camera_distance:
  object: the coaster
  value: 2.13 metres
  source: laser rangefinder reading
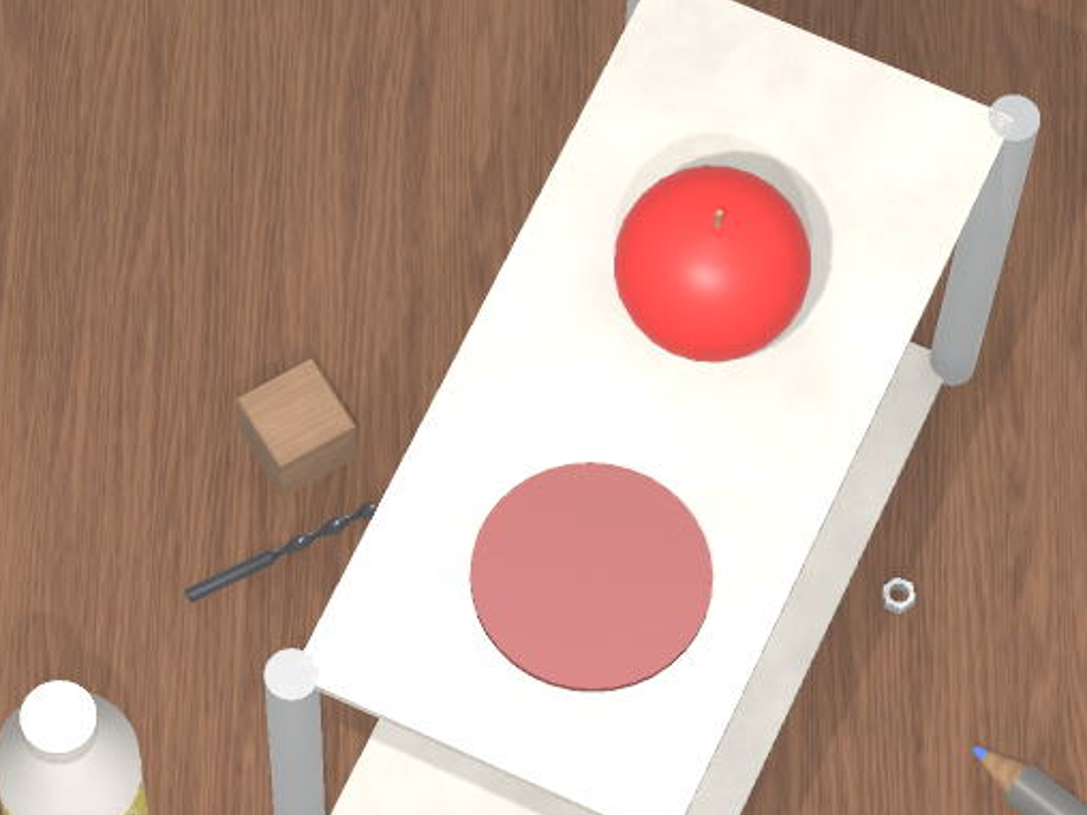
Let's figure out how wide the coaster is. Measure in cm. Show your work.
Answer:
Distance ≈ 213.0 cm (as stated)
Opposite edges: (471, 577), (711, 577)
Span in pixels = 711 - 471 = 240 px
Focal length ≈ 4850 px
Real span = distance · span in pixels / focal length = 213.0 · 240 / 4850 = 10.5 cm
